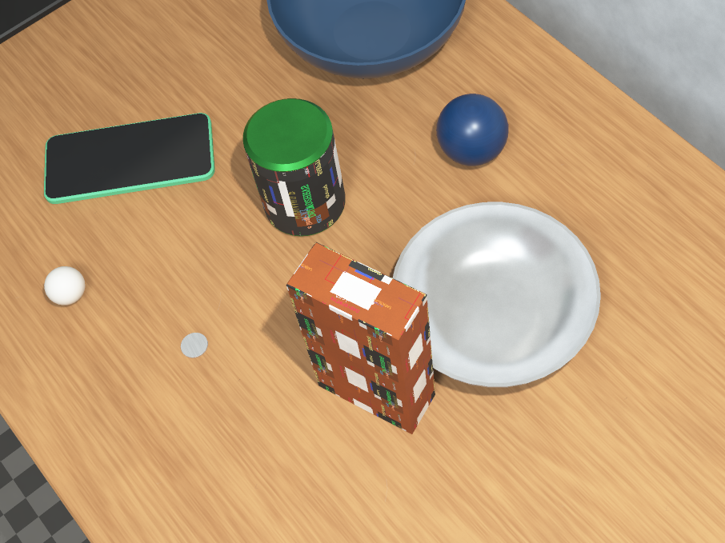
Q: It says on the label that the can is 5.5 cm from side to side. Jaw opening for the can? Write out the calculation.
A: Physical span = 5.5 cm, as given
Answer: 5.5 cm
